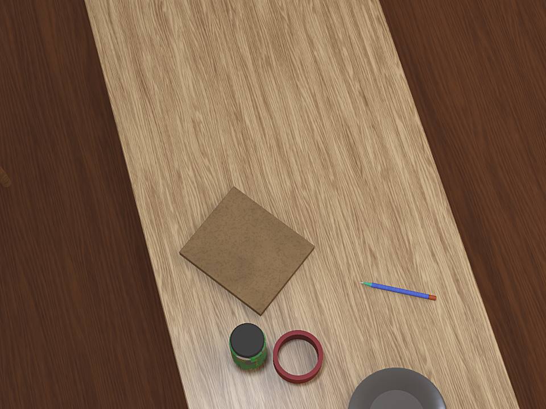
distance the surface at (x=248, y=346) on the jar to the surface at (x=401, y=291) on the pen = 0.34 metres
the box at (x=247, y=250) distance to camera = 2.11 metres
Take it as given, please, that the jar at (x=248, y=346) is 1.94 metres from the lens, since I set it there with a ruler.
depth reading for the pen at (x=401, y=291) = 2.1 metres
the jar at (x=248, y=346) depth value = 1.94 metres
